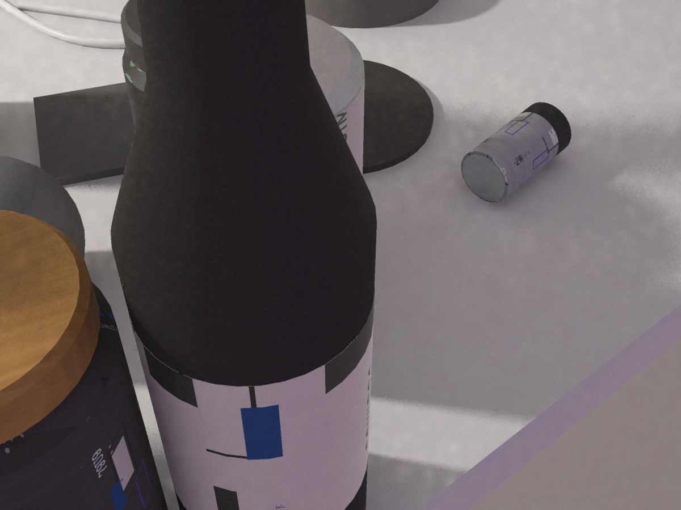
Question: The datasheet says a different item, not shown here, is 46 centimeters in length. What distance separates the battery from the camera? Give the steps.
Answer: True span ≈ 5.5 cm
Opposite edges: (469, 188), (564, 116)
Apparent span = √((564 - 469)² + (188 - 116)²) = 119 px
Focal length ≈ 910 px
Depth = focal length · true span / apparent span = 910 · 5.5 / 119 = 42.1 cm
